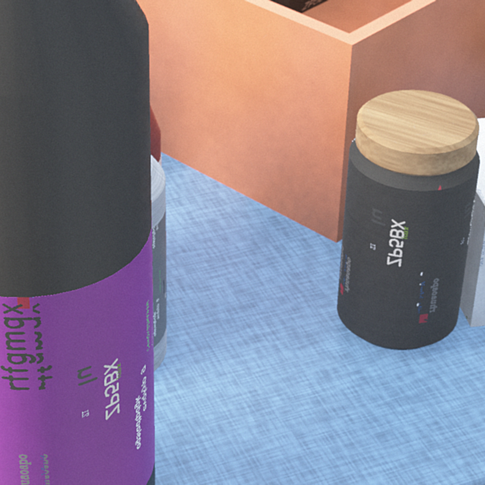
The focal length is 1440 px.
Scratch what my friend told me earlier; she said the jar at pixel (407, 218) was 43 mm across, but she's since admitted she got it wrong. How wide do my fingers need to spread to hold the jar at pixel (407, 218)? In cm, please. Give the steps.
Depth ≈ 67.4 cm
Opposite edges: (344, 211), (470, 228)
Apparent span = √((470 - 344)² + (228 - 211)²) = 127 px
Actual span = depth × apparent span / focal length = 67.4 × 127 / 1440 = 5.9 cm
